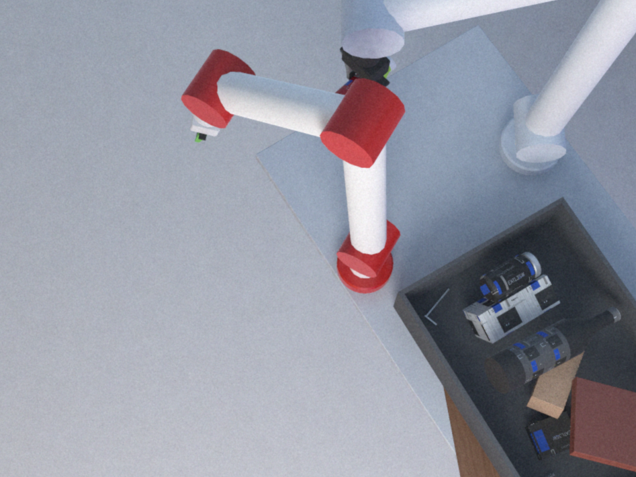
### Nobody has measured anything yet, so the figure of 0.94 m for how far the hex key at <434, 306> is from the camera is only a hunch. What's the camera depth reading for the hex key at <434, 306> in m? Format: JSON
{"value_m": 2.14}

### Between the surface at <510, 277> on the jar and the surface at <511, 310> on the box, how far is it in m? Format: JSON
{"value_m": 0.07}

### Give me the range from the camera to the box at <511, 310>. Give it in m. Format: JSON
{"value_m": 2.04}

